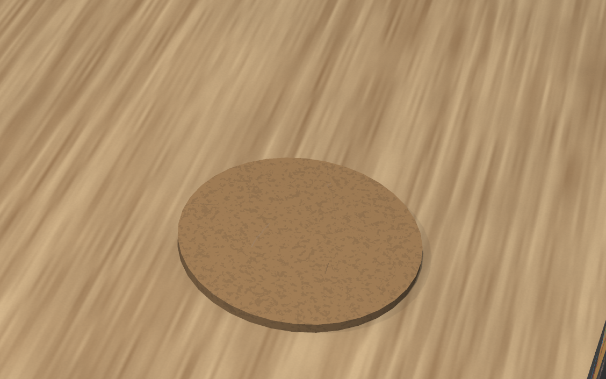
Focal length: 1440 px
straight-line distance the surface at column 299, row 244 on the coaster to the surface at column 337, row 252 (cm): 1.4
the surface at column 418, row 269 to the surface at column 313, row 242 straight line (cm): 4
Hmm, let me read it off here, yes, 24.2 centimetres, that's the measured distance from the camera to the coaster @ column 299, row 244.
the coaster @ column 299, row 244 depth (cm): 24.2
